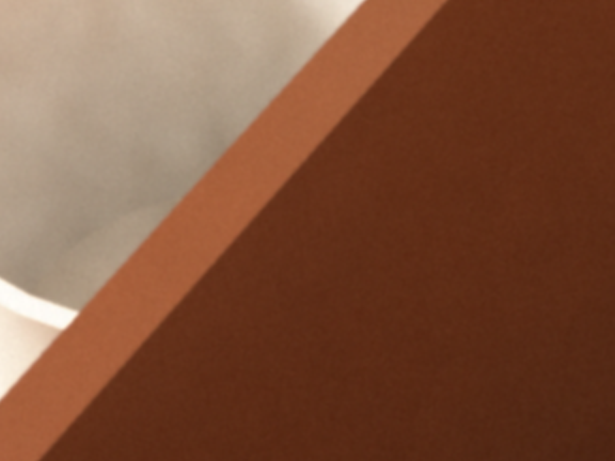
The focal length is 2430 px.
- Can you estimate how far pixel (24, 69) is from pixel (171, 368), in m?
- 0.165m or so.
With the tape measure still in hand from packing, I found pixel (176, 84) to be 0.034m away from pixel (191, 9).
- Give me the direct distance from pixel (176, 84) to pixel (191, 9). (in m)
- 0.034m, going by the figure you gave.
